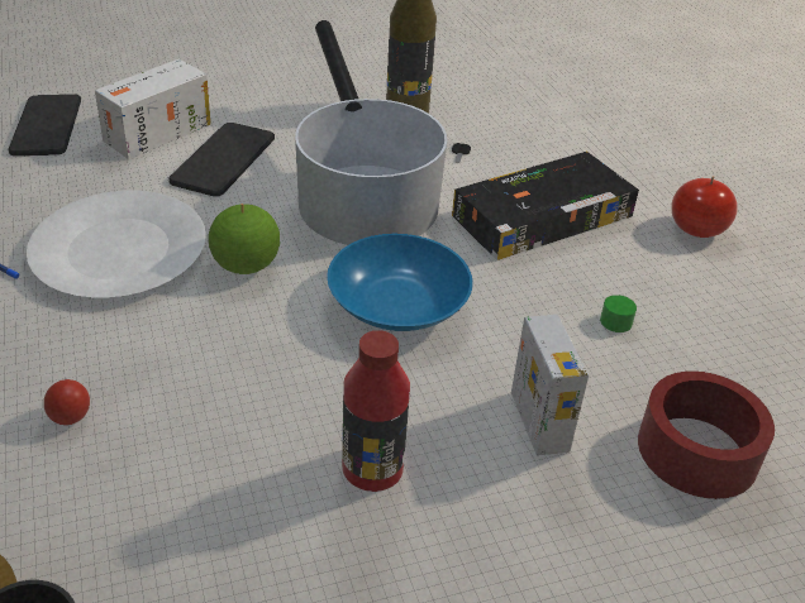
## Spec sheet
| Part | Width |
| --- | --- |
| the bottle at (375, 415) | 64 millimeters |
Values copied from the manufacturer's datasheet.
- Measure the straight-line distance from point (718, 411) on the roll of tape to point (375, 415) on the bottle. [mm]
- 411 millimeters
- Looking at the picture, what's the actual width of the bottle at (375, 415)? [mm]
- 64 millimeters
